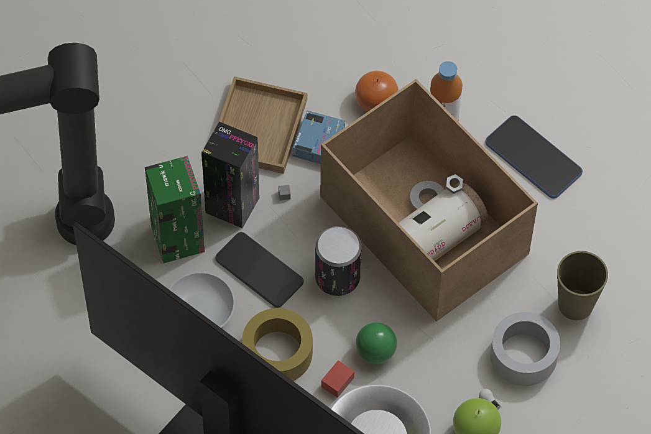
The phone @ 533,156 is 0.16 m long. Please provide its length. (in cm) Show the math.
True size = 16.0 cm (as stated)
So the length is 16.0 cm.
